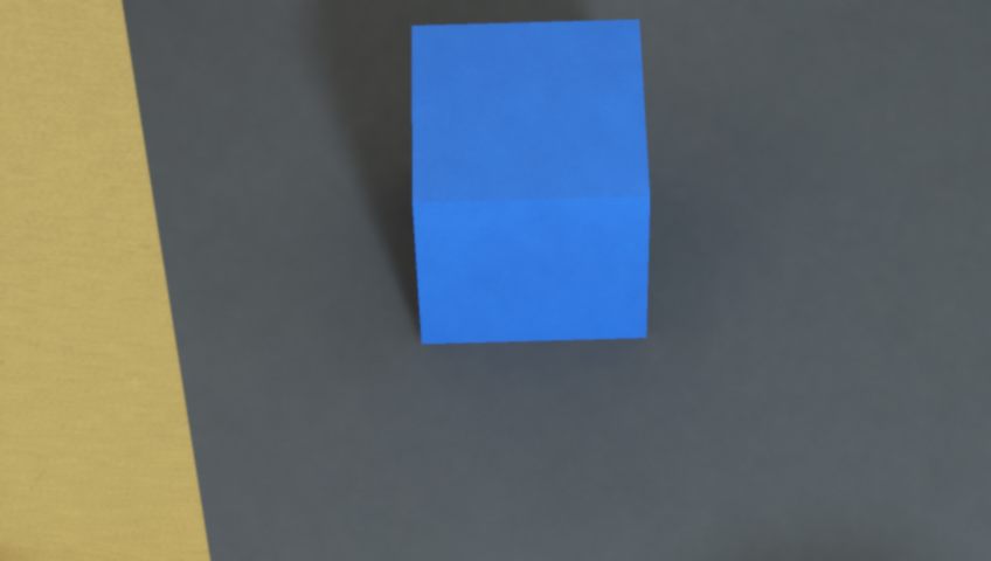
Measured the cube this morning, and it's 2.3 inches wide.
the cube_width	2.3 inches
